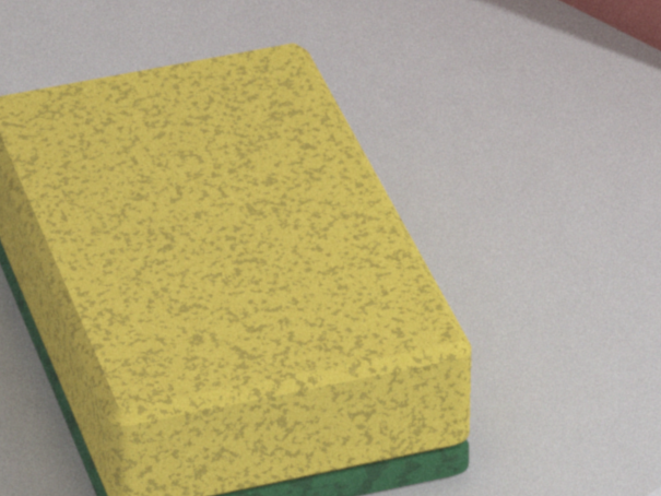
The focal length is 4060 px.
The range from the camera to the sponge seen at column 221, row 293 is 69 cm.
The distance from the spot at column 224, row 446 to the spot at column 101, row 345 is 2.7 cm.
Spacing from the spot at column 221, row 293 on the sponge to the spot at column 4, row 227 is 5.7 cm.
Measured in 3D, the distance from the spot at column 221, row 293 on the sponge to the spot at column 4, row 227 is 5.7 cm.
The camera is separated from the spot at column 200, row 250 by 69.9 cm.
